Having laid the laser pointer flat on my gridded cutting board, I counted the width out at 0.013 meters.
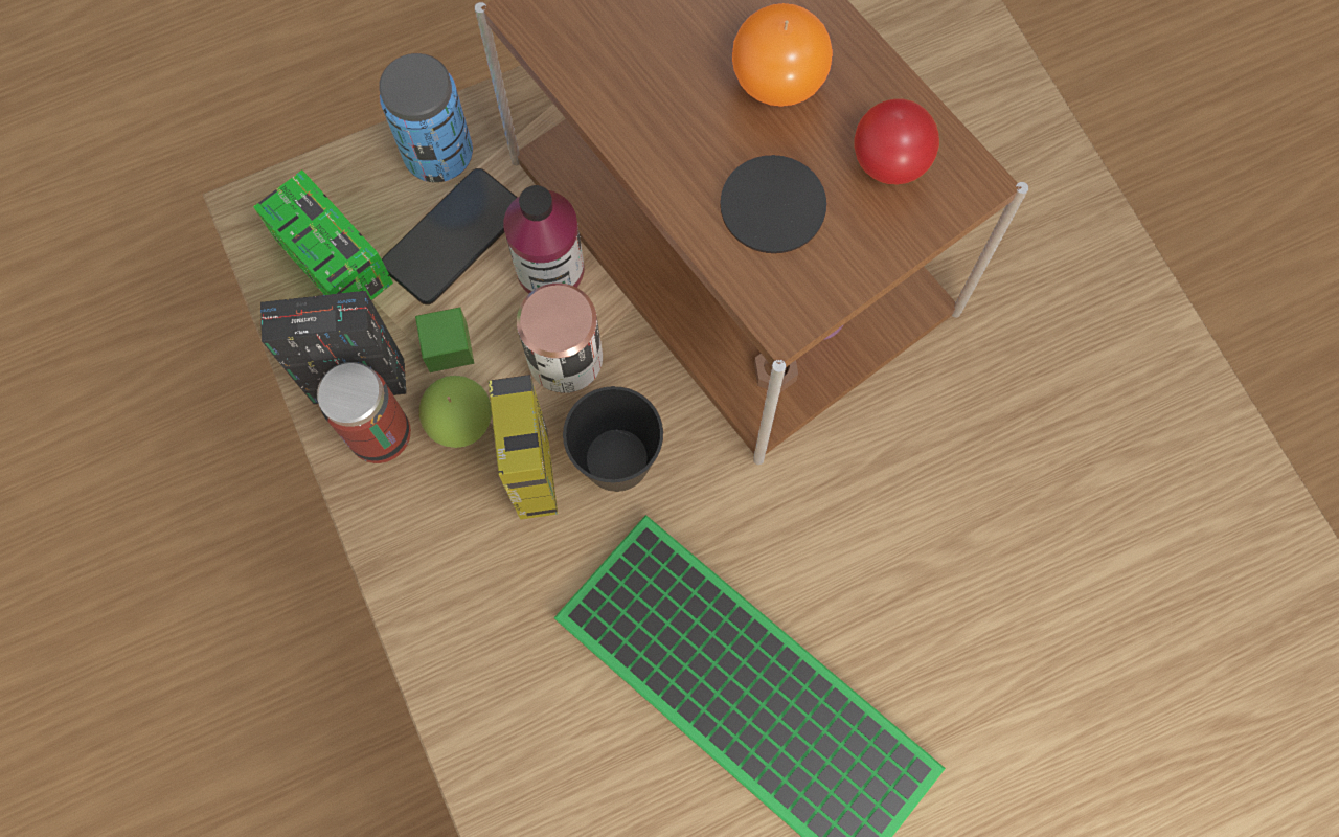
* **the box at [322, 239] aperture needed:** 0.06 meters.
